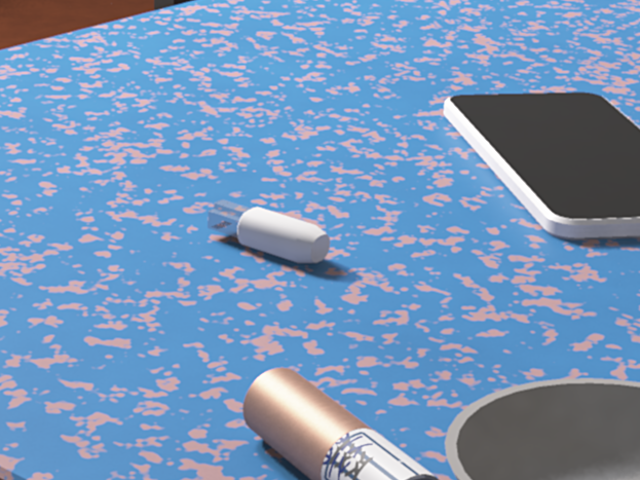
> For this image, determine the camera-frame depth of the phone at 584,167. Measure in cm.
74.7 cm.
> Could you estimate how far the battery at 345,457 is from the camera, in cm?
49.4 cm.
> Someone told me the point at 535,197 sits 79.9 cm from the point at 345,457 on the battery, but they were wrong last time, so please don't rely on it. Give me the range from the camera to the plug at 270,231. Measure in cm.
66 cm.
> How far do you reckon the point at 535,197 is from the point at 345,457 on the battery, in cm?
24.3 cm.
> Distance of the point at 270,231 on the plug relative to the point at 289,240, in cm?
0.8 cm.
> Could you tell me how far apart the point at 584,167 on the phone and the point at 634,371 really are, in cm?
16.9 cm.
